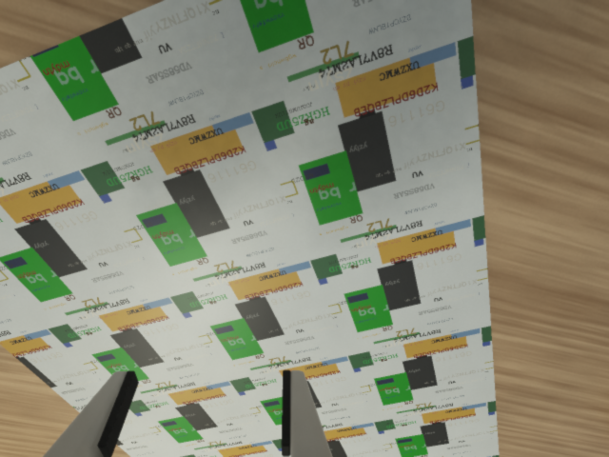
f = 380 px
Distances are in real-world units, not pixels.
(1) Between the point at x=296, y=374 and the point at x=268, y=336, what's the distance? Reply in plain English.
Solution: The segment joining the point at x=296, y=374 and the point at x=268, y=336 has a length of 52 mm.
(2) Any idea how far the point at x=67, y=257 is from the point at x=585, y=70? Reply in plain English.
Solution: Between the point at x=67, y=257 and the point at x=585, y=70, the distance is 180 mm.
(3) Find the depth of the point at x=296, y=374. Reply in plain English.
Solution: The camera is separated from the point at x=296, y=374 by 119 mm.
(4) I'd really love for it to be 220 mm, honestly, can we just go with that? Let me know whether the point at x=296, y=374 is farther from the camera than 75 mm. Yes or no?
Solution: yes
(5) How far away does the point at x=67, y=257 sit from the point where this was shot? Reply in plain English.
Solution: The z-distance from the camera to the point at x=67, y=257 is 141 mm.
